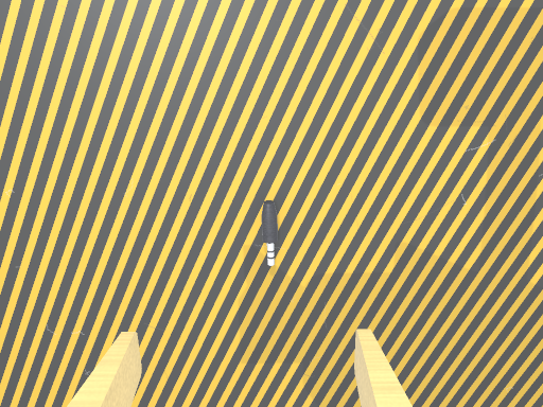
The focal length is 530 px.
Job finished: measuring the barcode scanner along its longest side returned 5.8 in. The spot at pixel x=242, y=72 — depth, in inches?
9.4 in
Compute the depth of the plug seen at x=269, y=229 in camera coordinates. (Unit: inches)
10.2 in
